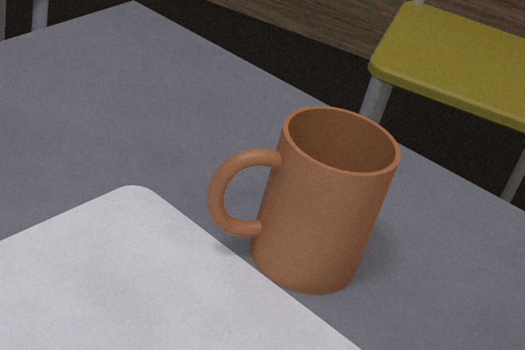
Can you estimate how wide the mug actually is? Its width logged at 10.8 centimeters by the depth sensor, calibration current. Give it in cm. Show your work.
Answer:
True size ≈ 10.8 cm (your figure)
So the width is 10.8 cm.
